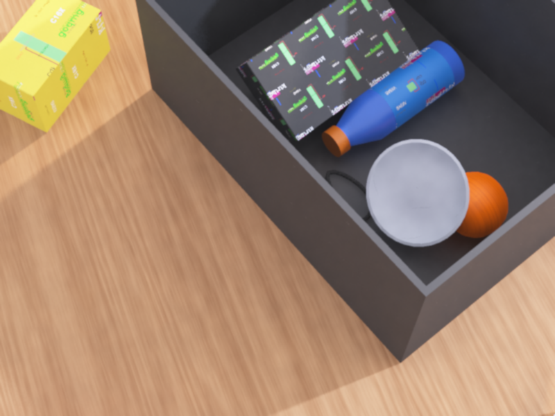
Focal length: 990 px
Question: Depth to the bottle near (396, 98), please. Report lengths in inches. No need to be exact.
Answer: Roughly 40 in.

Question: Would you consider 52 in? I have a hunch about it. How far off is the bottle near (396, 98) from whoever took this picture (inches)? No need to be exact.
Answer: It's roughly 40 in from the lens.

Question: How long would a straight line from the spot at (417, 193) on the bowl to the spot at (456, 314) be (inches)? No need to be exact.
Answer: Looks like 5 in.

